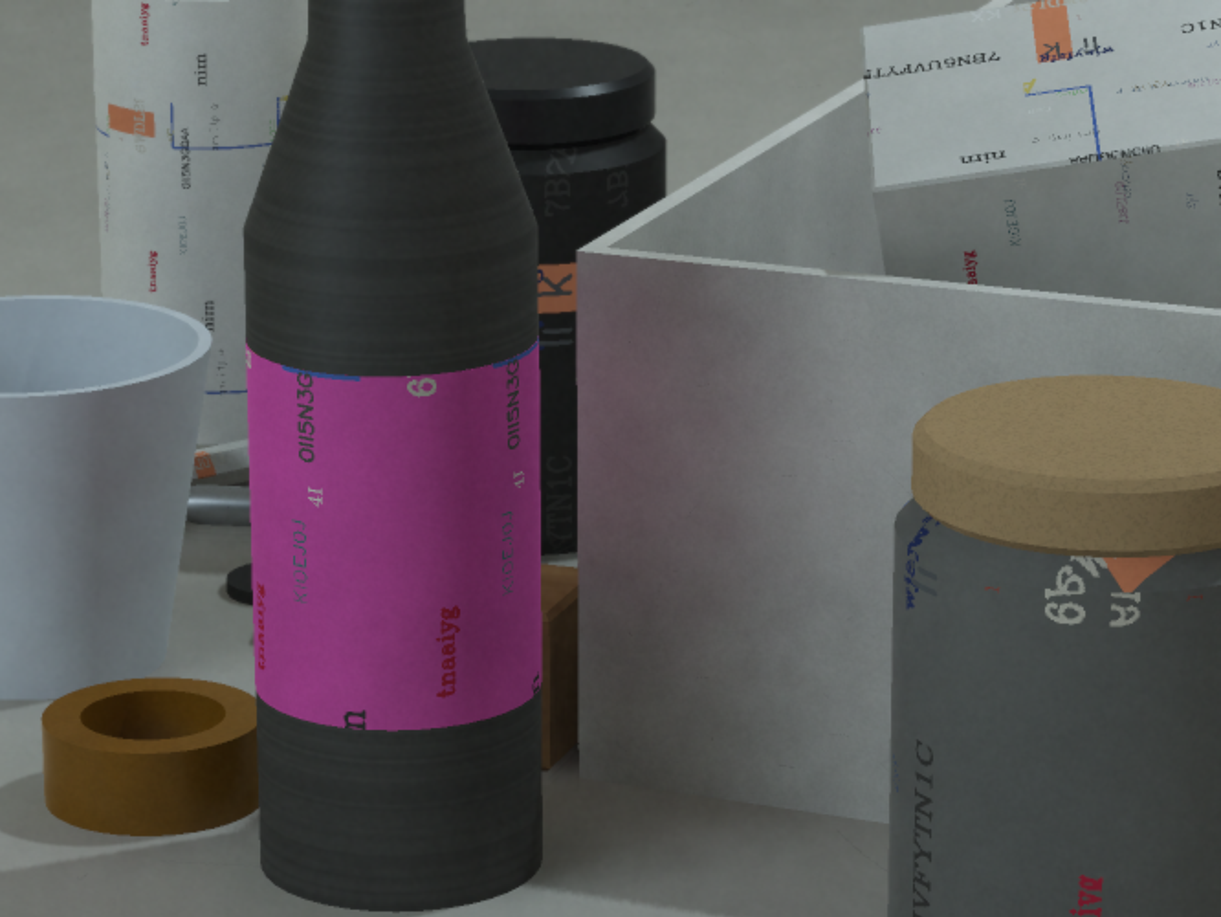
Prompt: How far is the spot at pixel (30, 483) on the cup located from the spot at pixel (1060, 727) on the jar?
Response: About 11.8 inches, straight-line.

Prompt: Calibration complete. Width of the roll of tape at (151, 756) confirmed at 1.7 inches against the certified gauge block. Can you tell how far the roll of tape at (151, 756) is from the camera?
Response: The depth is 40 inches.

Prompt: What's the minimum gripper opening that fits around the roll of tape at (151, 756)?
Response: 1.7 inches wide.

